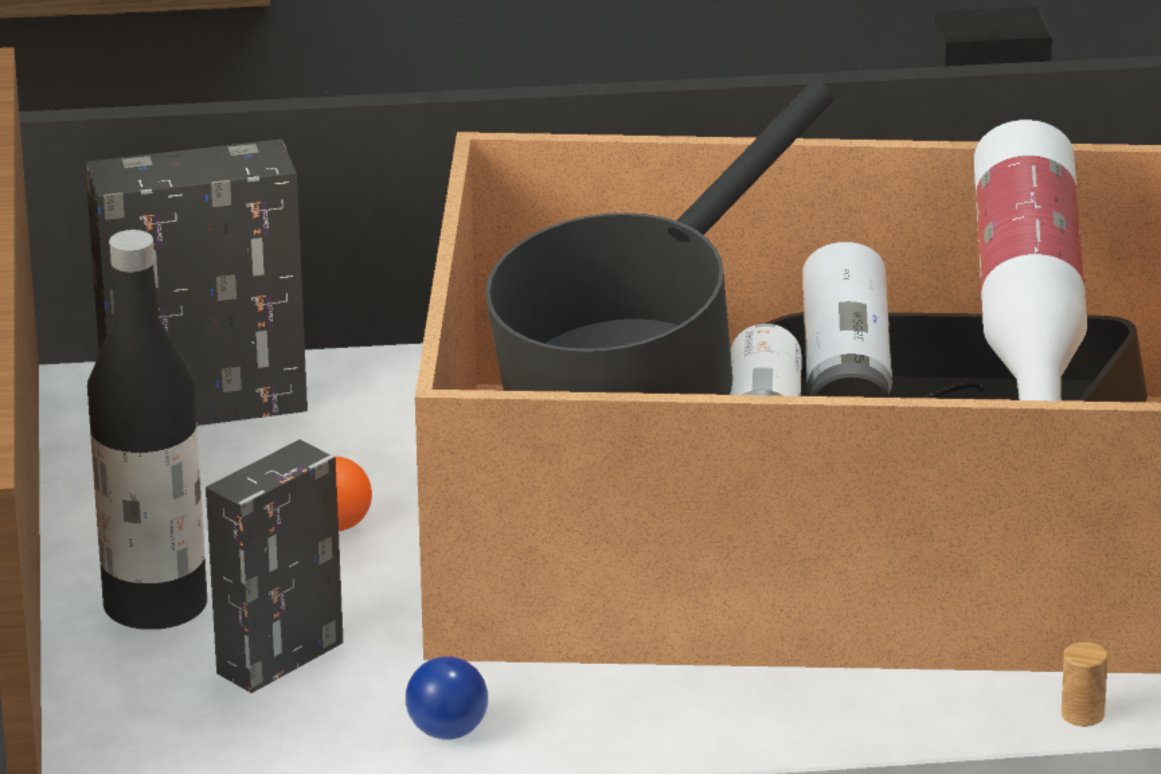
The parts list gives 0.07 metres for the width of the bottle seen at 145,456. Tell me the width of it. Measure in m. 0.07 metres
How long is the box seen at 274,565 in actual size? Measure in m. 0.15 metres.
